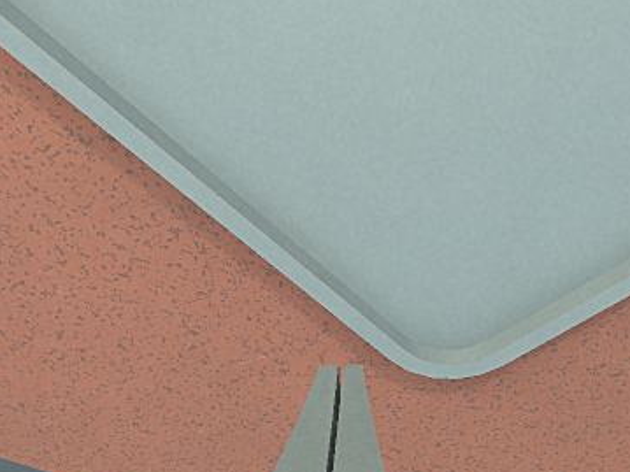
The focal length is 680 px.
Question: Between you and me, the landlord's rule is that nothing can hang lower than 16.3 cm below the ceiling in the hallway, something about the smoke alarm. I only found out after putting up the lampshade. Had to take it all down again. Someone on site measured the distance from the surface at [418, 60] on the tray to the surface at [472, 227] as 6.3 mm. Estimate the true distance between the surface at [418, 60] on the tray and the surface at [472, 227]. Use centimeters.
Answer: Roughly 6.3 cm. The 6.3 mm figure must have the wrong number or unit.

